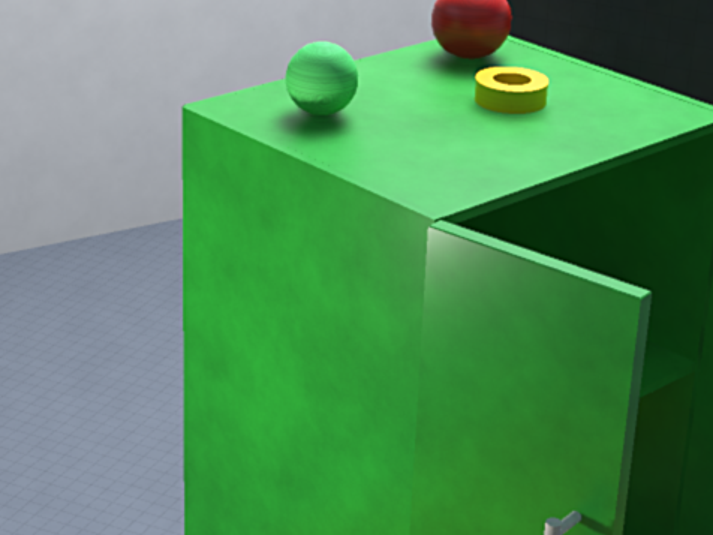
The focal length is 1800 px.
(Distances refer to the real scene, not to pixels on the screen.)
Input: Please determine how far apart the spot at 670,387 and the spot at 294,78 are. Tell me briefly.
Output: Somewhere around 0.45 m.
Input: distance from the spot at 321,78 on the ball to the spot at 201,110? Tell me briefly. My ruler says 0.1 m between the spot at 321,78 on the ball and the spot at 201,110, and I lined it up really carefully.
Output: I get 0.1 m.
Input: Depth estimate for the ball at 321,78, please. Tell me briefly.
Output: The depth is 1.34 m.
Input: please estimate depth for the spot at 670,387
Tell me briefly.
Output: The depth is 1.53 m.
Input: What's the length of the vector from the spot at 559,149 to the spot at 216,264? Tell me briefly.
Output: I get 0.28 m.
